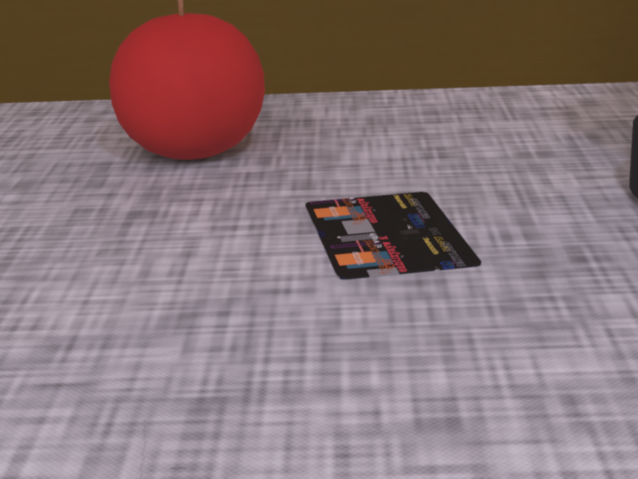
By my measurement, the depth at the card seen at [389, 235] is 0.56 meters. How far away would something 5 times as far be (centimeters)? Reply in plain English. That comes to 280 cm.
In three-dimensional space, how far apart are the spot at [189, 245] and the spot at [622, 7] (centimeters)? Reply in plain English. The Euclidean distance from the spot at [189, 245] to the spot at [622, 7] measures 76.2 cm.
